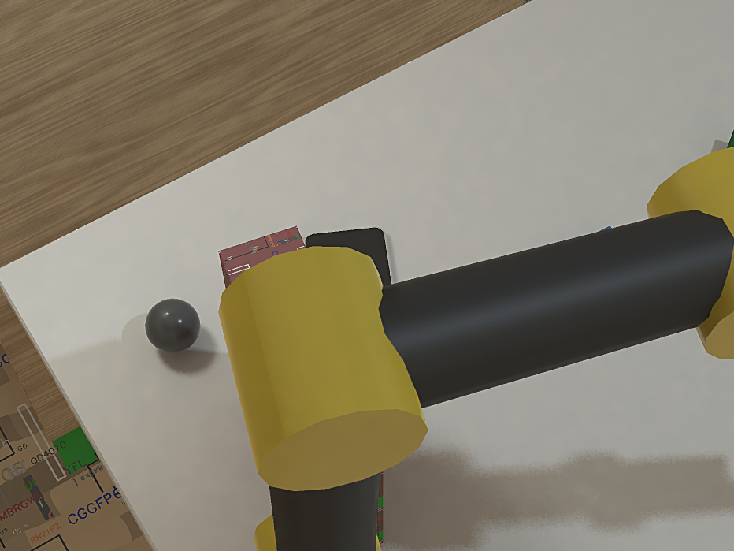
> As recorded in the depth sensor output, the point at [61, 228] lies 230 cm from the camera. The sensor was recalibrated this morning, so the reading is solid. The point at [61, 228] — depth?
230 cm
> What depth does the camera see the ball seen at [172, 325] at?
approximately 156.9 cm
